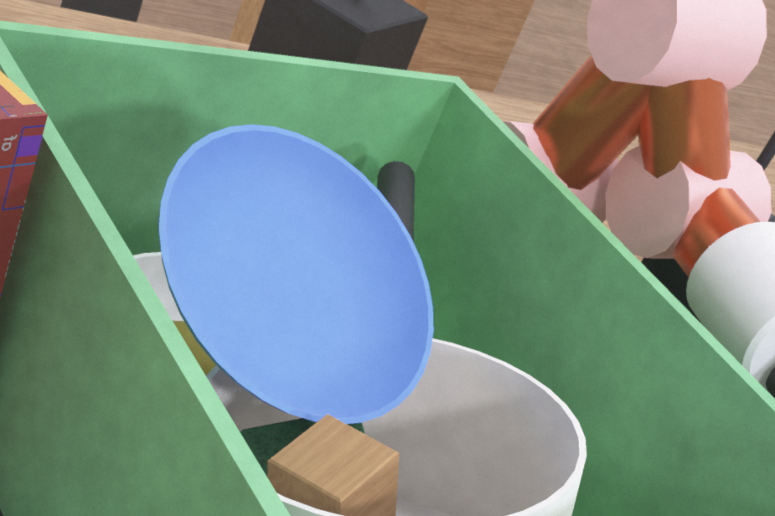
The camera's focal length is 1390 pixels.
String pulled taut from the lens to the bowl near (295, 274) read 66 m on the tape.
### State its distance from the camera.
Roughly 65.9 cm. The 66 m figure must have the wrong number or unit.

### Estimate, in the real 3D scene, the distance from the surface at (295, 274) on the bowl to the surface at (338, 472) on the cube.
13.4 cm

